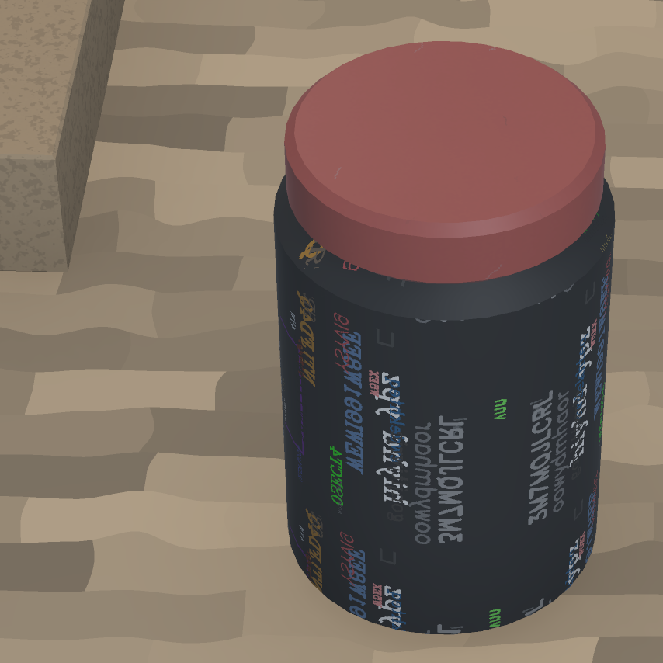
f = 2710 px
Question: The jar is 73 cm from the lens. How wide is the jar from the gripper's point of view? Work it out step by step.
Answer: Depth ~ 73.0 cm, as given
Opposite edges: (279, 337), (607, 337)
Size in the image = 607 - 279 = 328 px
Actual size = depth * size in the image / focal length = 73.0 * 328 / 2710 = 8.8 cm
